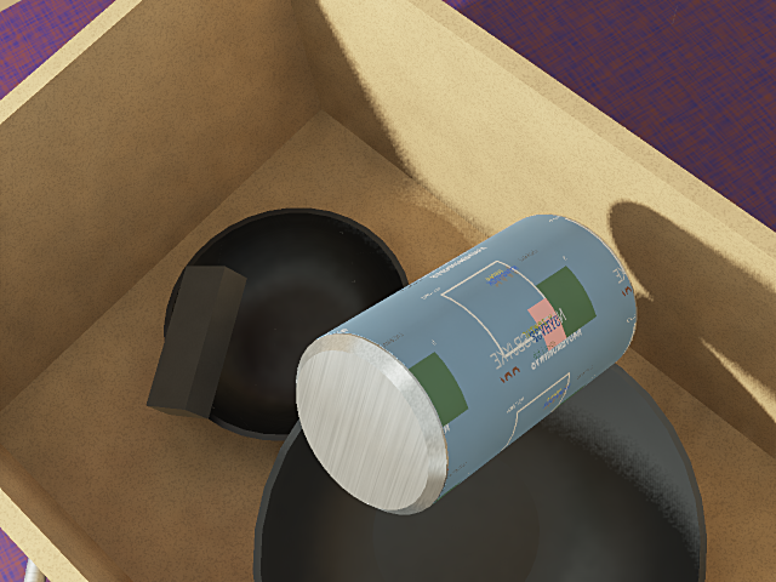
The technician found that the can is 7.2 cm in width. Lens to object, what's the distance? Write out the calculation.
Physical size: about 7.2 cm, as given
Endpoints: (421, 277), (516, 439)
Size in the image = sqrt((516 - 421)^2 + (439 - 277)^2) = 188 px
Focal length: about 1270 px
Depth = focal length * physical size / size in the image = 1270 * 7.2 / 188 = 48.6 cm
